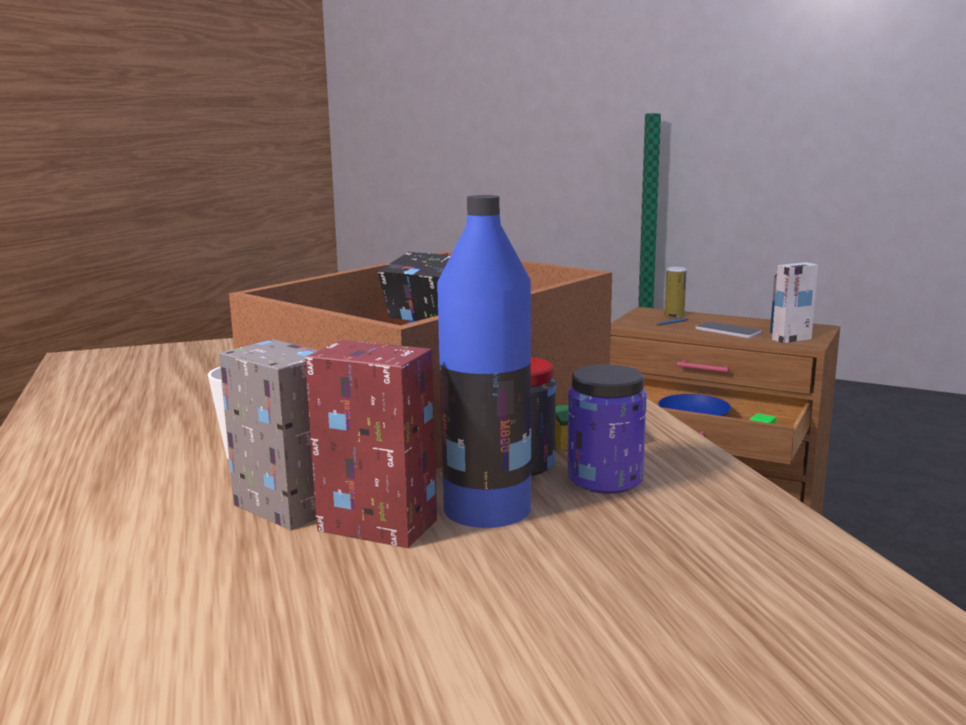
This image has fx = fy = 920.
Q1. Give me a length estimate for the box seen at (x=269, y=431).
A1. 0.176m.

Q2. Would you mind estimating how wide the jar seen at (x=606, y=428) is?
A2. 0.078m.

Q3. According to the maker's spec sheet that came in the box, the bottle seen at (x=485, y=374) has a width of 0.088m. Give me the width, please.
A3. 0.088m.

